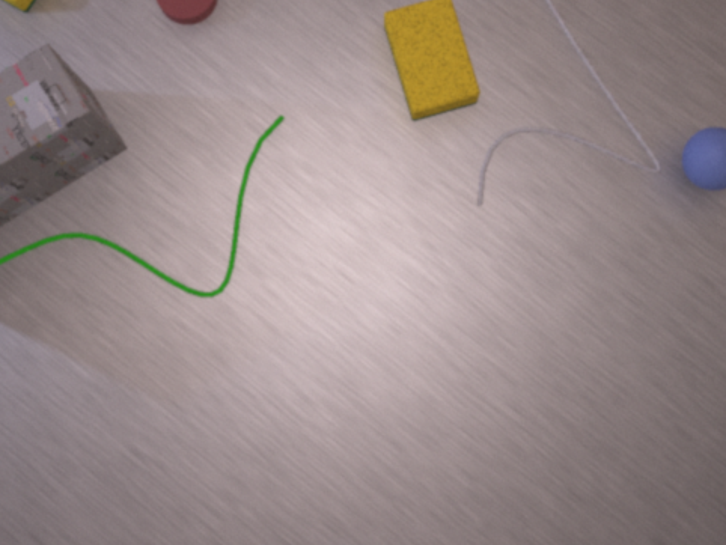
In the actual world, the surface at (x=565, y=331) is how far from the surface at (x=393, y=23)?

31.6 cm

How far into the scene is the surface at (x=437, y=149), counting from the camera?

104.3 cm

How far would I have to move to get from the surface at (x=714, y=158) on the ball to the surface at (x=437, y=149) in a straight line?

24.4 cm

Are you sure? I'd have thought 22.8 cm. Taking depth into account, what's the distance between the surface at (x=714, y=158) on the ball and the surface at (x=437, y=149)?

24.4 cm

